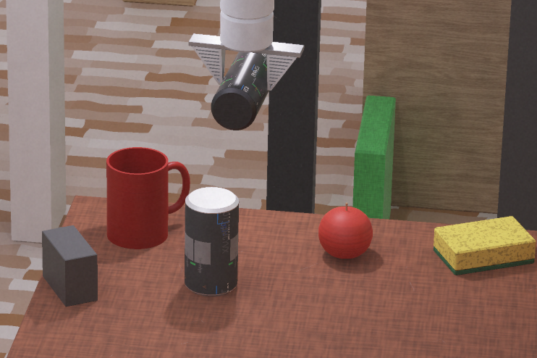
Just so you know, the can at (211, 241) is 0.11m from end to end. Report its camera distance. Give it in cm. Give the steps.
Real span = 11.0 cm (your figure)
Edge pixels: (211, 187), (211, 296)
Span in pixels = 296 − 187 = 109 px
Focal length ≈ 2530 px
Distance = focal length × real span ÷ span in pixels = 2530 × 11.0 ÷ 109 = 255.3 cm
